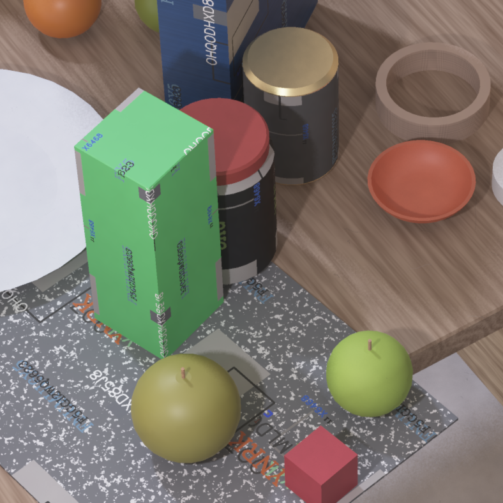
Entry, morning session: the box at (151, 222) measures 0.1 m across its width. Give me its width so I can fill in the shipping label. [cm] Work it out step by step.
Actual size = 10.0 cm (as stated)
Answer: 10.0 cm
